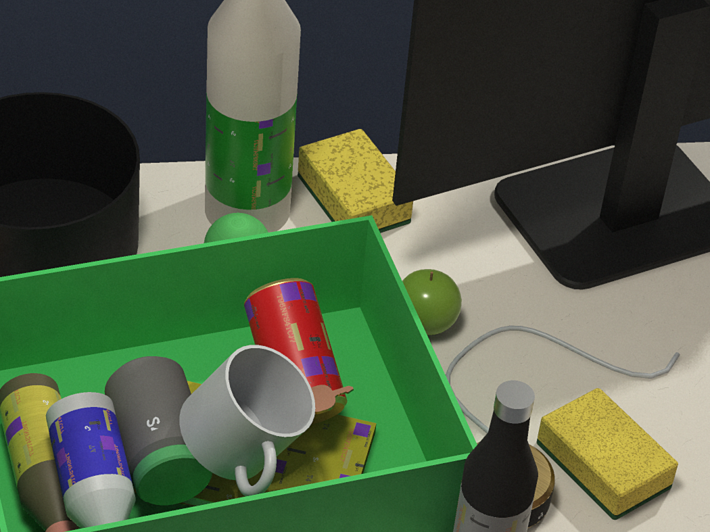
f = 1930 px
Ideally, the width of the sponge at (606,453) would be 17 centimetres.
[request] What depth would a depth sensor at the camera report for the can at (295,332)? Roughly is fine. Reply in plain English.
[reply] Seen from the camera, the can at (295,332) lies at a depth of 172 centimetres.
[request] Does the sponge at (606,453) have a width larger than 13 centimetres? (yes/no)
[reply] No
